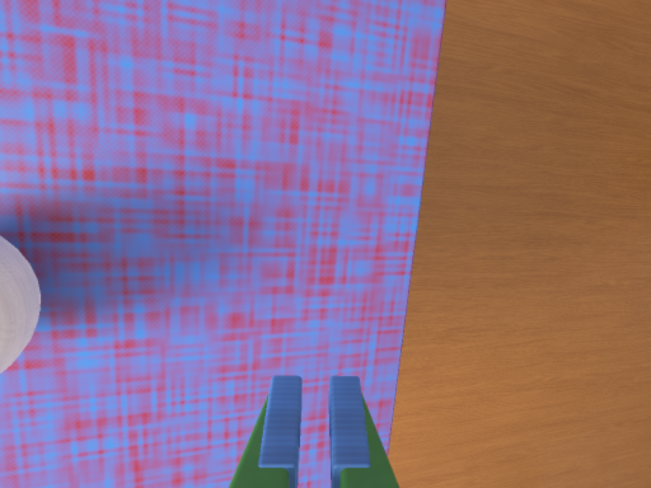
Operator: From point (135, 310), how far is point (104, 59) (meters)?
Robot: 0.107 m
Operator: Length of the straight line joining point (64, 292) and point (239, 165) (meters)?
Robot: 0.094 m
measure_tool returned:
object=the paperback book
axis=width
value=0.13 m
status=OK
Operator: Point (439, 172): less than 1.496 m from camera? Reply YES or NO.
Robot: YES
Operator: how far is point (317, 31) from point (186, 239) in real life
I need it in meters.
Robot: 0.112 m
